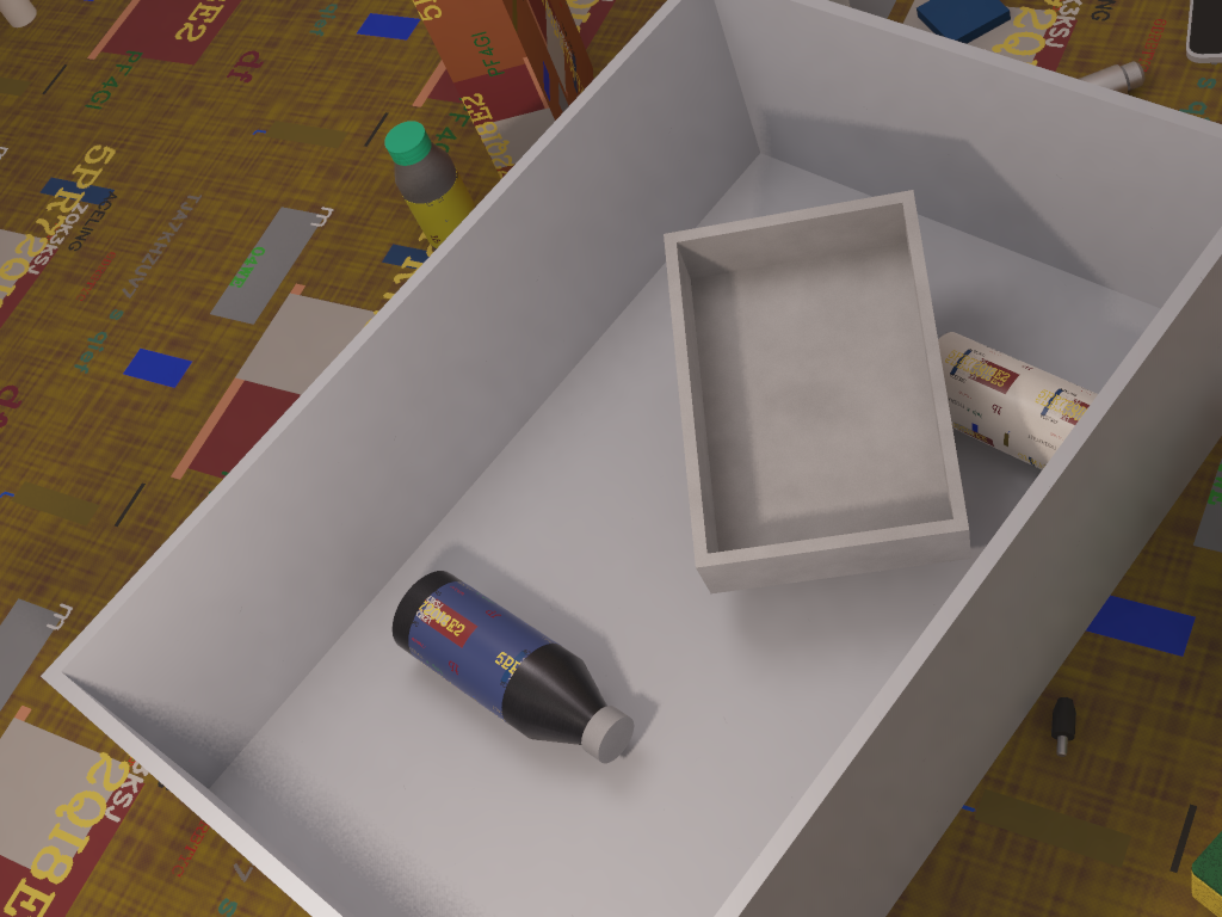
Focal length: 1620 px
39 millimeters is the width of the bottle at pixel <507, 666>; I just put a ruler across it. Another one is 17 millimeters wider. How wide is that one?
56 millimeters.
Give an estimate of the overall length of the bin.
161 millimeters.
